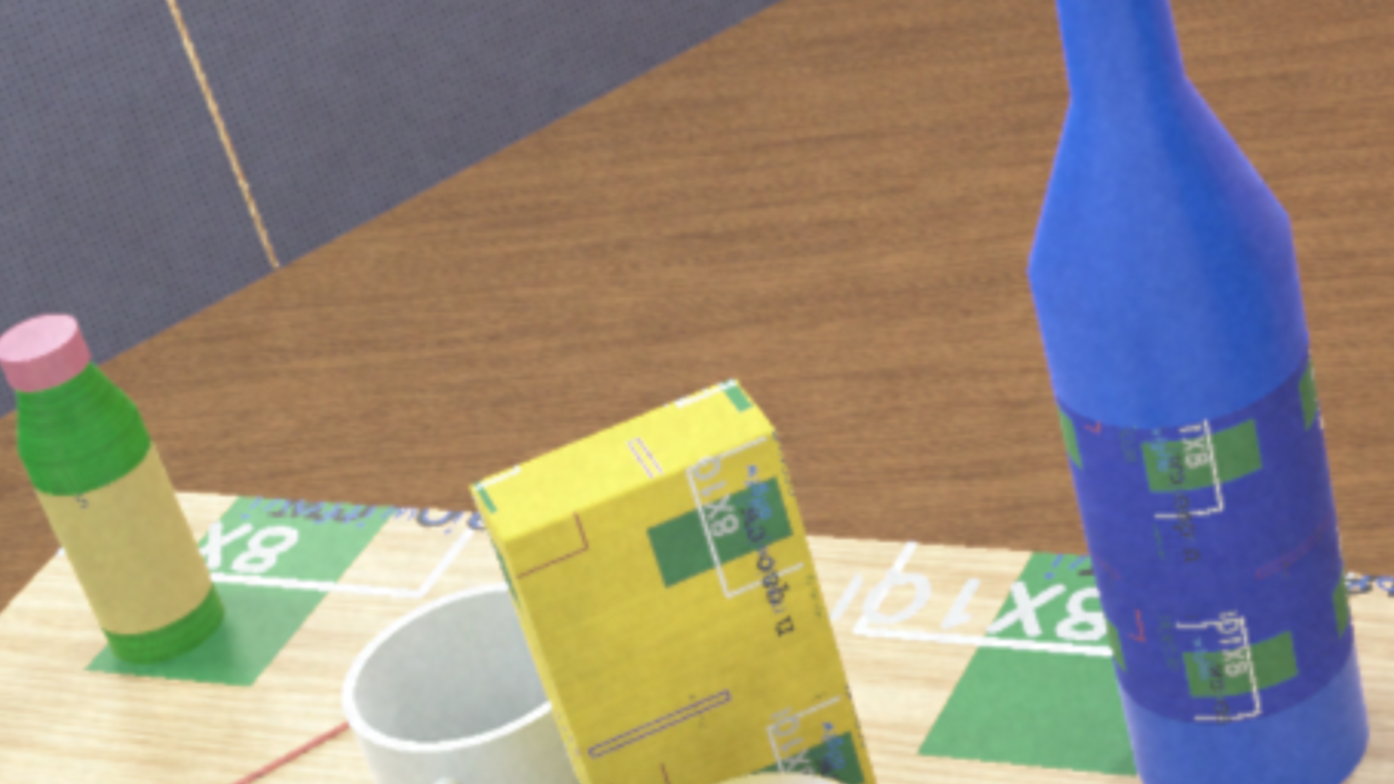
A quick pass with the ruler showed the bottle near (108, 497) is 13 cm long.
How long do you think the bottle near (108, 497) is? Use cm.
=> 13
